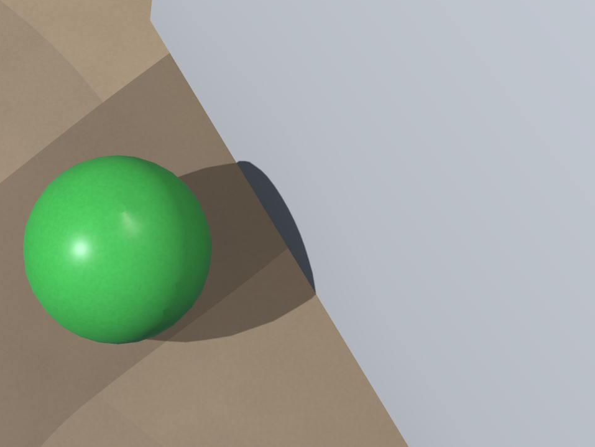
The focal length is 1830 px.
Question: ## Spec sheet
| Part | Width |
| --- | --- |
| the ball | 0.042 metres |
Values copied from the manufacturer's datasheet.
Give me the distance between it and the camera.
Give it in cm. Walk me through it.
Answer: Physical size ≈ 4.2 cm (as stated)
Edge pixels: (23, 240), (210, 258)
Size in the image = √((210 − 23)² + (258 − 240)²) = 188 px
Distance = focal length × physical size / size in the image = 1830 × 4.2 / 188 = 40.9 cm
